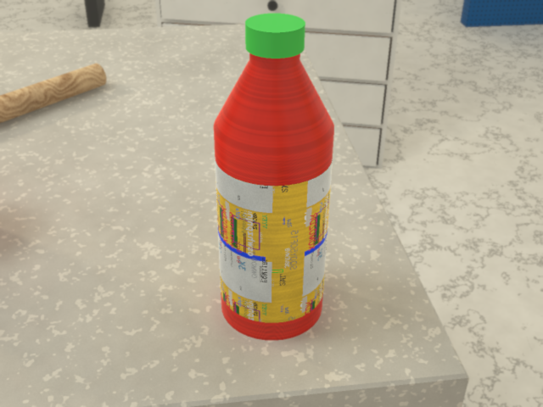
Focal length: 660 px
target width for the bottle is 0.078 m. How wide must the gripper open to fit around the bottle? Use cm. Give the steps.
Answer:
Depth: about 36.2 cm
Endpoints: (215, 176), (331, 176)
Size in pixels = 331 - 215 = 116 px
Actual size = depth * size in pixels / focal length = 36.2 * 116 / 660 = 6.4 cm
